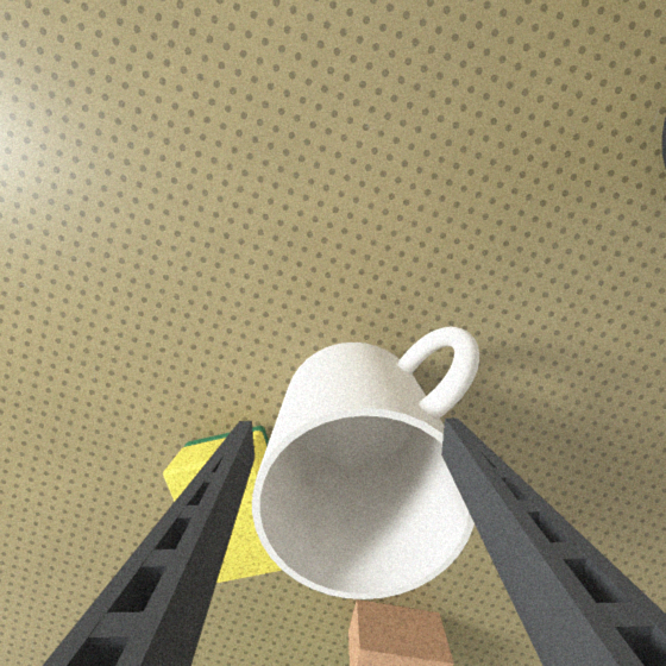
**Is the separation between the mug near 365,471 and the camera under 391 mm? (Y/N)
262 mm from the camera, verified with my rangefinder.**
Y

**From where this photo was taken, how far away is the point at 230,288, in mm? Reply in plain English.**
It's 243 mm away.

